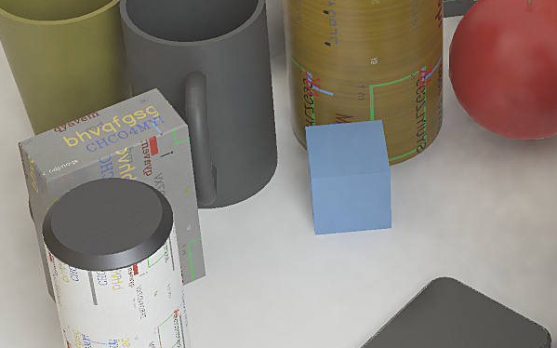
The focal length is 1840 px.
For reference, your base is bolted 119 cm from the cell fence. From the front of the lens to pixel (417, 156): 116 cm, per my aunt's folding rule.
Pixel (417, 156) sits 116 cm from the camera.
